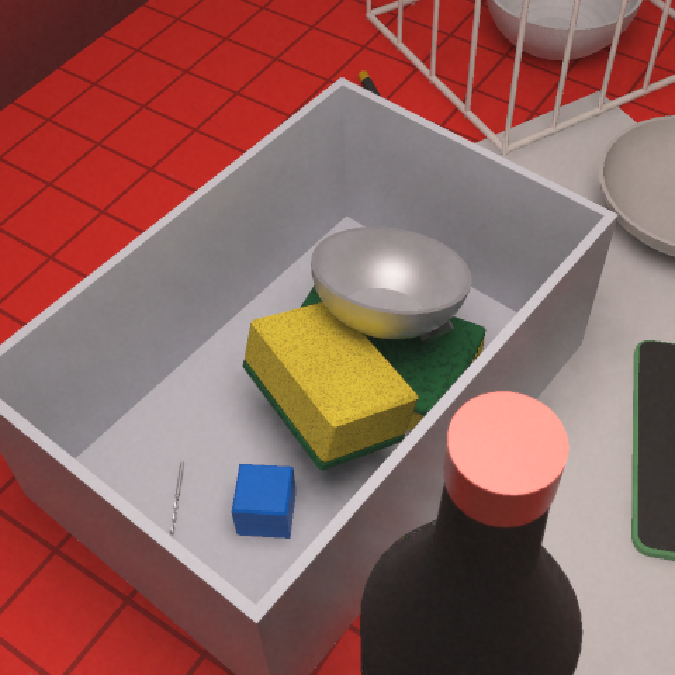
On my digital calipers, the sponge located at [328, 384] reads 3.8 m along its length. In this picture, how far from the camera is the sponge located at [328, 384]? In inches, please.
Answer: 20.3 inches
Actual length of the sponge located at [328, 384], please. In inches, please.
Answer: About 3.8 inches, going by the photo. Is 3.8 m a typo?
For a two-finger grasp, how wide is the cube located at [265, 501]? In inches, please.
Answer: 1.3 inches
